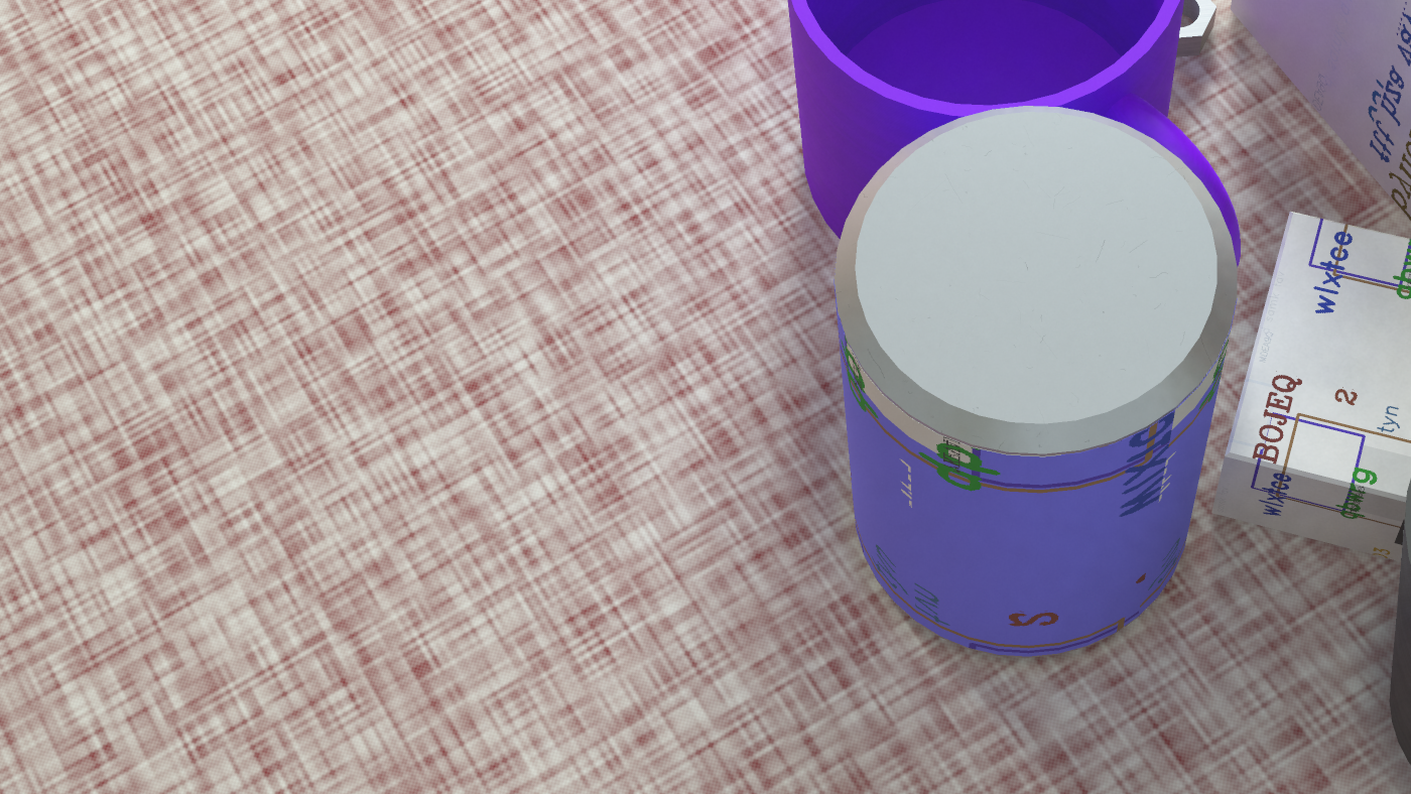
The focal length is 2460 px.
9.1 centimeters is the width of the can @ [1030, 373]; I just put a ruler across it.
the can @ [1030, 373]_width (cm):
9.1
